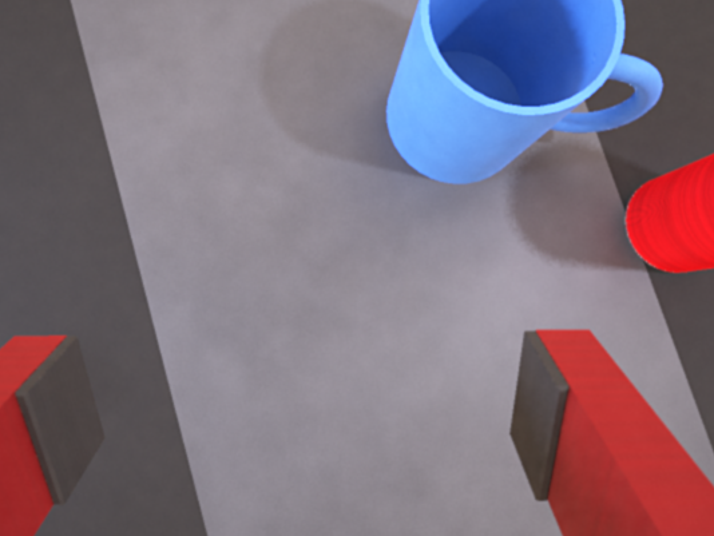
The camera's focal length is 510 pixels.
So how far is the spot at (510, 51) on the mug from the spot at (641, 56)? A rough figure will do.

about 0.09 meters

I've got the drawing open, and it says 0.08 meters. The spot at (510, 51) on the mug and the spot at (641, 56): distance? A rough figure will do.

0.08 meters

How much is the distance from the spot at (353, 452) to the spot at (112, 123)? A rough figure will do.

about 0.19 meters

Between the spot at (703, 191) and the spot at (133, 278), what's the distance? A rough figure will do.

about 0.24 meters

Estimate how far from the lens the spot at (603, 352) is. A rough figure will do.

about 0.08 meters

